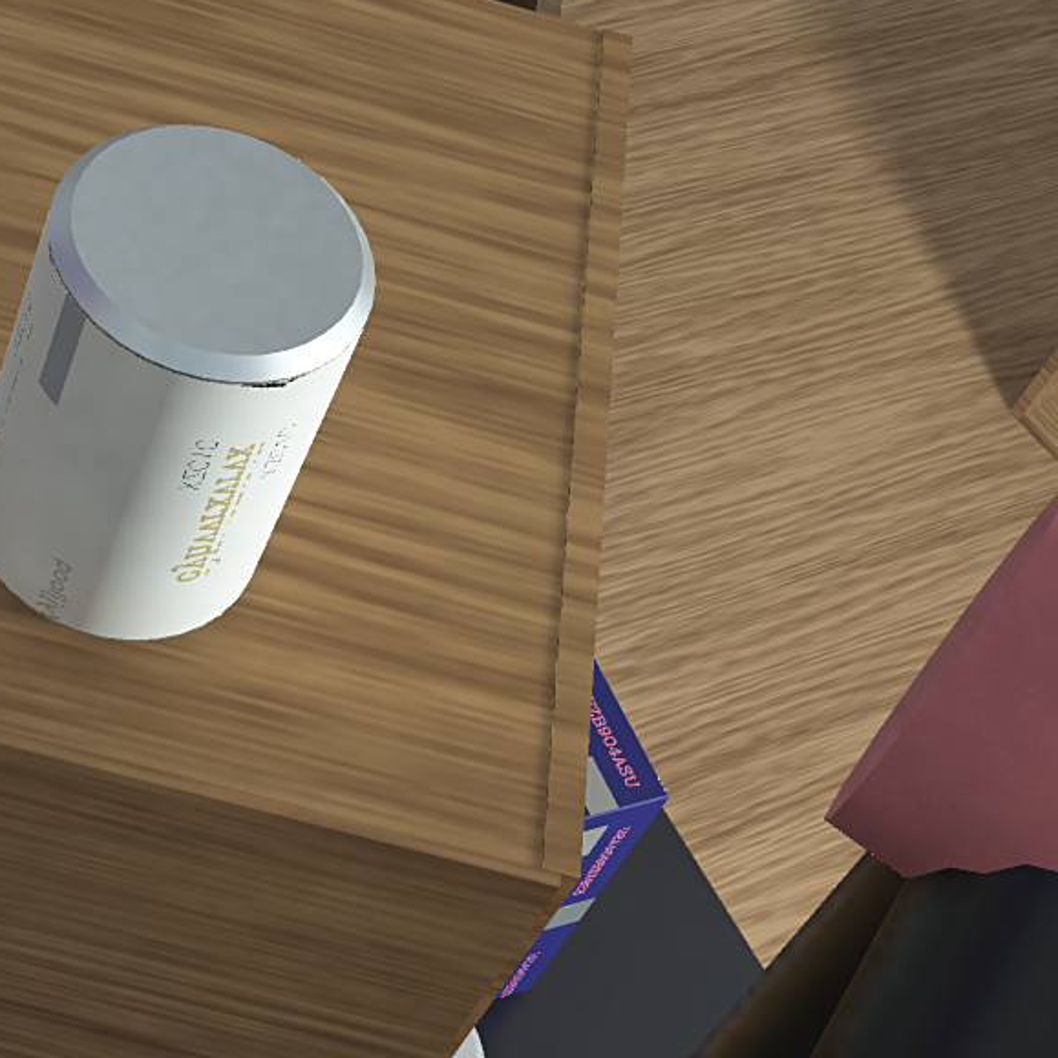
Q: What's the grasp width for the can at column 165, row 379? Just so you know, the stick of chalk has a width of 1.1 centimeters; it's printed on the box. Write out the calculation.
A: Depth ≈ 63.2 cm
Edge pixels: (17, 321), (309, 446)
Apparent span = √((309 − 17)² + (446 − 321)²) = 318 px
Focal length ≈ 2820 px
Actual span = depth × apparent span / focal length = 63.2 × 318 / 2820 = 7.1 cm
